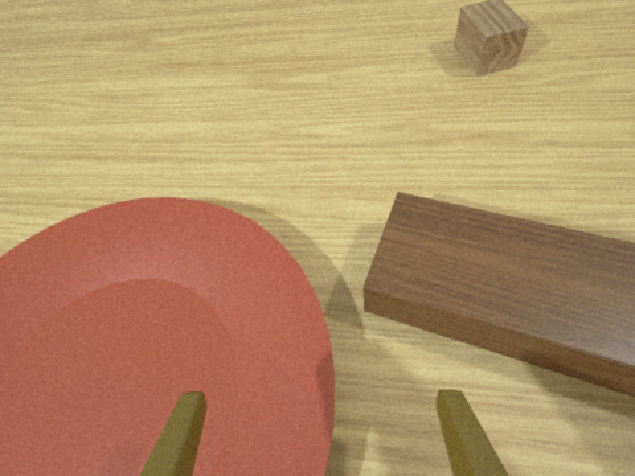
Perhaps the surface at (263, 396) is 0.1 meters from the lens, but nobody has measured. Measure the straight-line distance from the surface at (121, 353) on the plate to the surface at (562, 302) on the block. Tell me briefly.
0.21 meters or so.
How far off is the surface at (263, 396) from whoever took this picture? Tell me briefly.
0.18 meters, roughly.
